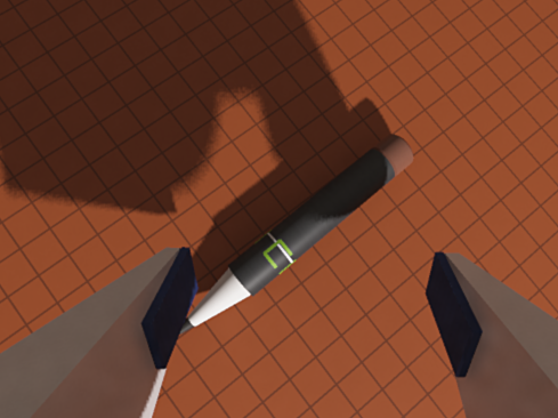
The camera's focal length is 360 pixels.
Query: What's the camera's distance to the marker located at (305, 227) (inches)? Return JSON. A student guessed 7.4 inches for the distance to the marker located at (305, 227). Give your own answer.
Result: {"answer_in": 4.5}
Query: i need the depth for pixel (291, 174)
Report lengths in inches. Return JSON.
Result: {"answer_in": 5.2}
